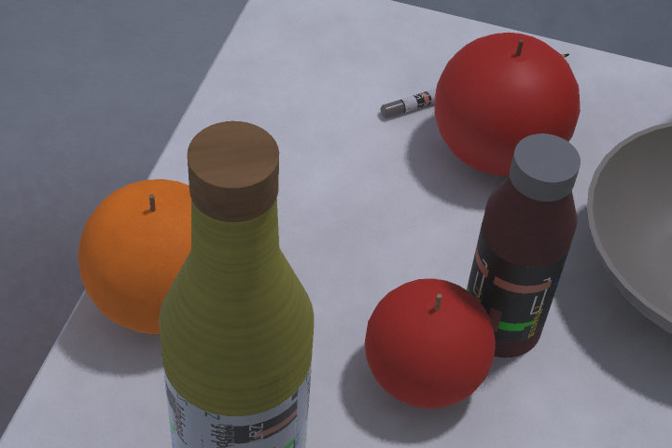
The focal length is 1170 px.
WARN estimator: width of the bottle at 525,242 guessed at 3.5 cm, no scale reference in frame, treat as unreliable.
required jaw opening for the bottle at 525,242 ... 4.3 cm
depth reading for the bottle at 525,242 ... 54.3 cm
